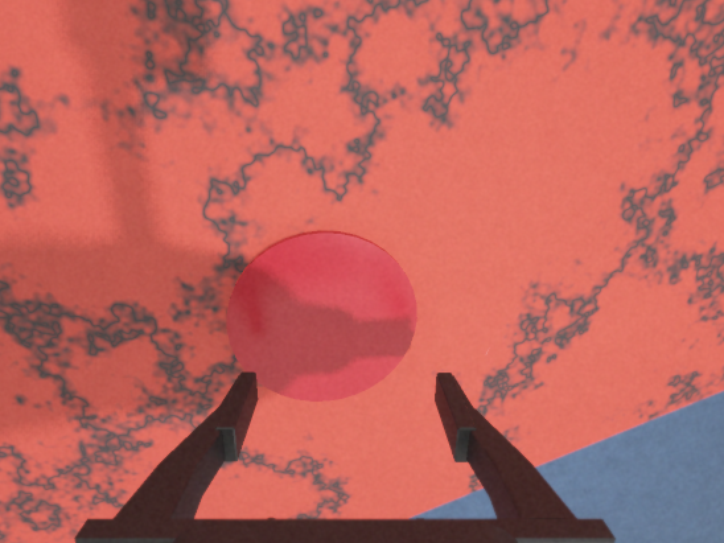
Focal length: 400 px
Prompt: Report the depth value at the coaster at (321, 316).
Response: Around 18 centimetres.

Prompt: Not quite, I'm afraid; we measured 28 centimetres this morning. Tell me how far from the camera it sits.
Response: 28 centimetres.

